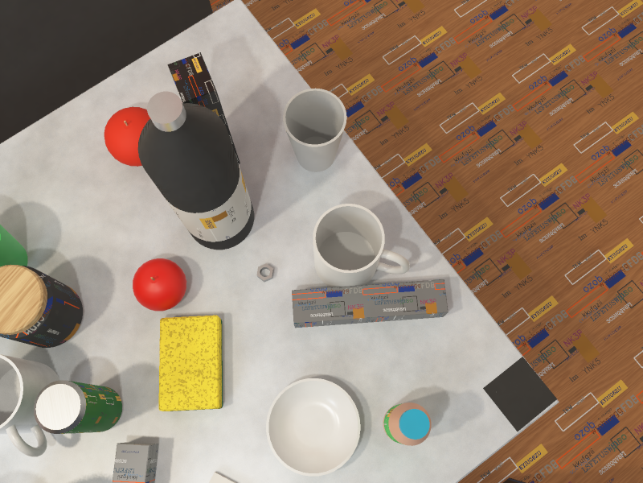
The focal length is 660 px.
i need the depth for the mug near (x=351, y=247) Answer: Roughly 84.5 centimetres.
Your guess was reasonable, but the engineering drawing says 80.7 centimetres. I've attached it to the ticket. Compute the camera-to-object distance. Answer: 80.7 centimetres, going by the figure you gave.
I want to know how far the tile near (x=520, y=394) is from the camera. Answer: It's 76.2 centimetres away.
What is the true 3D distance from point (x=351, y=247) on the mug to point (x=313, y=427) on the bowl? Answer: 21.5 centimetres
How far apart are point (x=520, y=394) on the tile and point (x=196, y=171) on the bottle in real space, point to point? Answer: Straight line: 45 centimetres.
